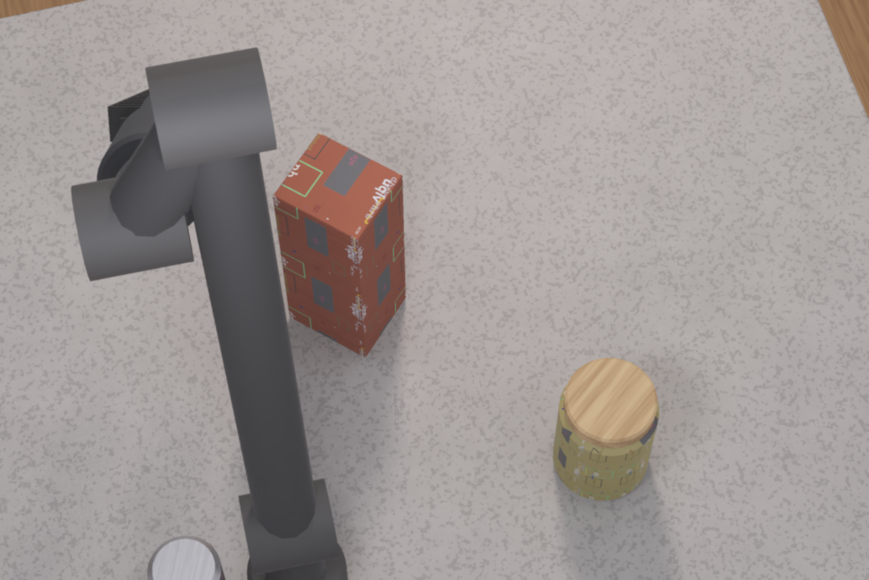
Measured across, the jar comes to 0.07 m.
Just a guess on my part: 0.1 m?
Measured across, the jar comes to 0.07 m.
